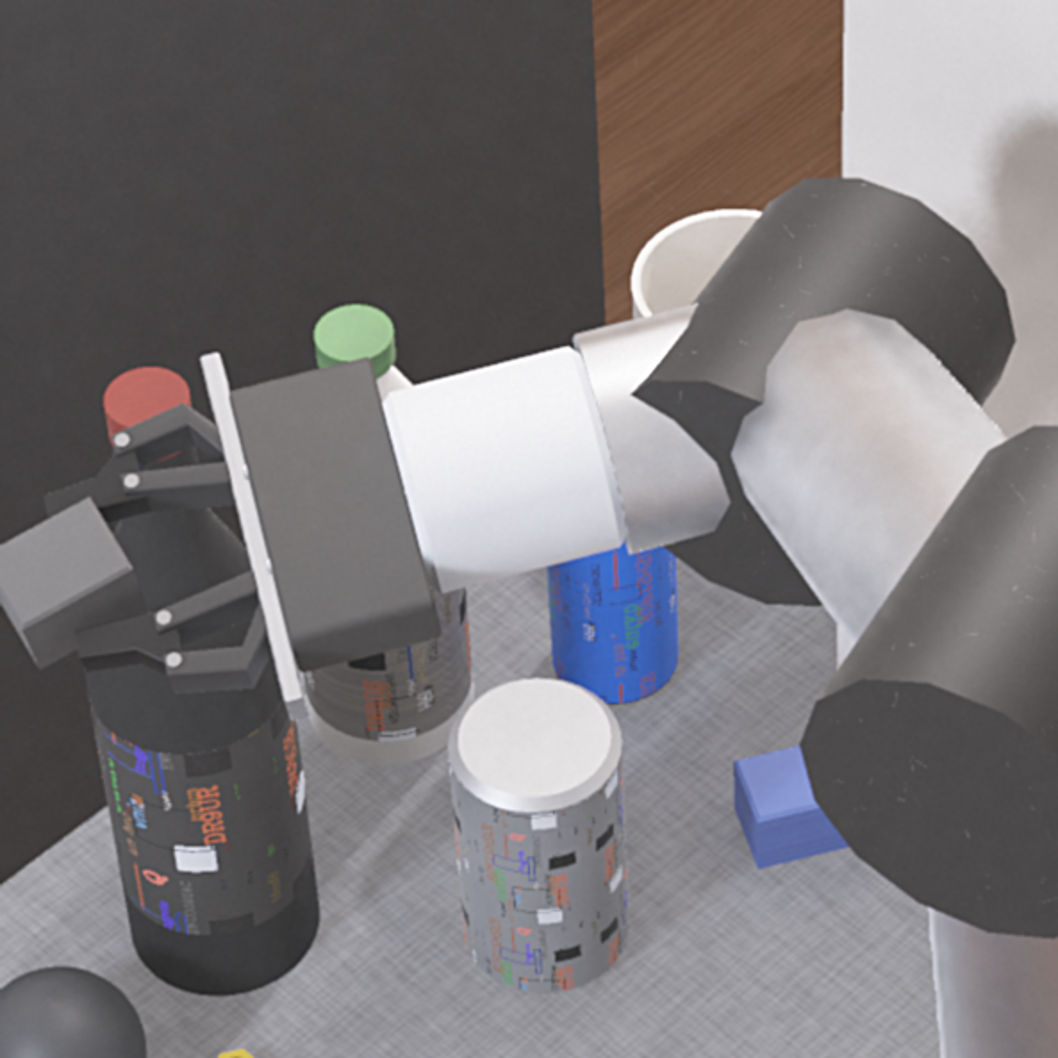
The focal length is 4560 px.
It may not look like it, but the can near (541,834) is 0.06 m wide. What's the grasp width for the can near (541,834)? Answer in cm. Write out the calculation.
True size = 6.0 cm, as given
Answer: 6.0 cm
